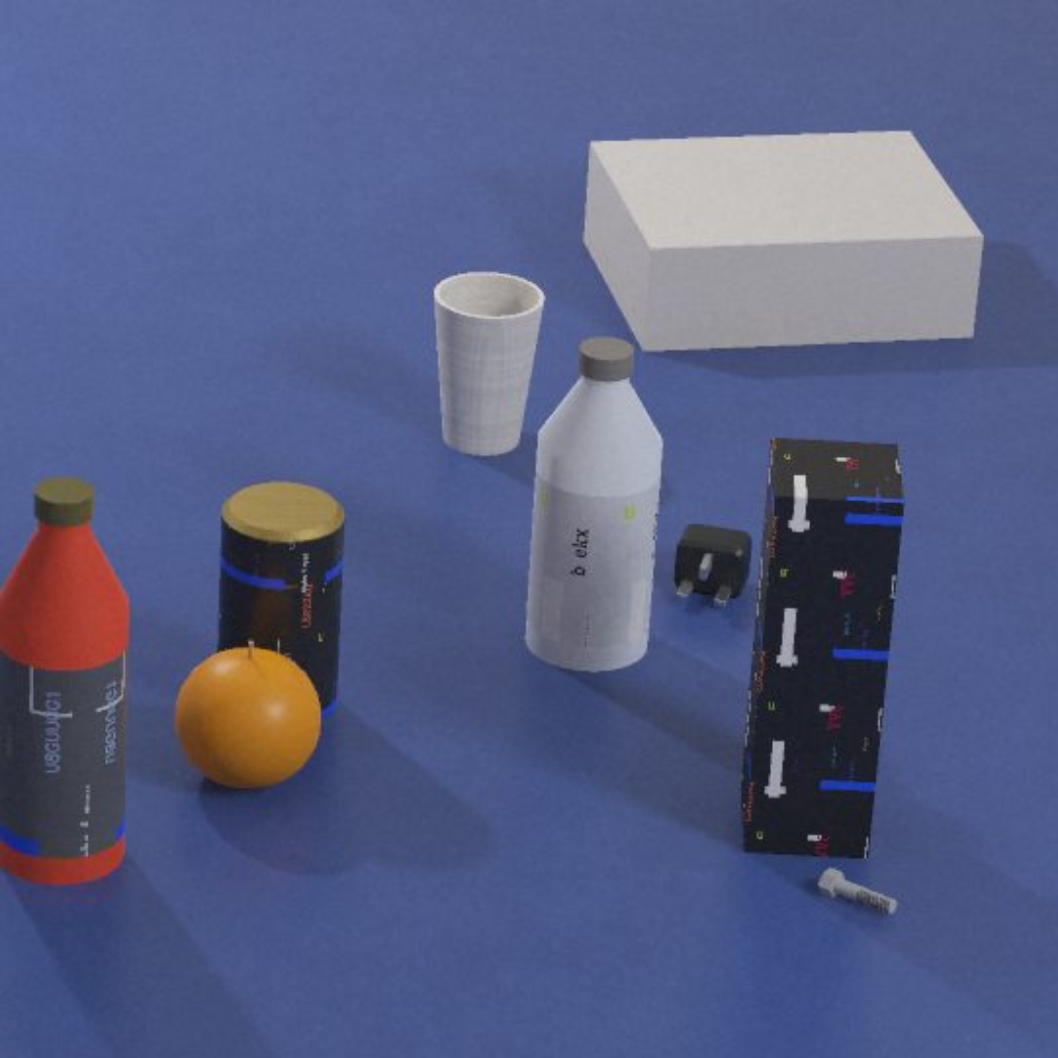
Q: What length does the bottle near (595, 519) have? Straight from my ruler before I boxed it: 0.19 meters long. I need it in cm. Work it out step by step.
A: Real size = 19.0 cm (your figure)
No estimate is needed, so the answer is 19.0 cm.
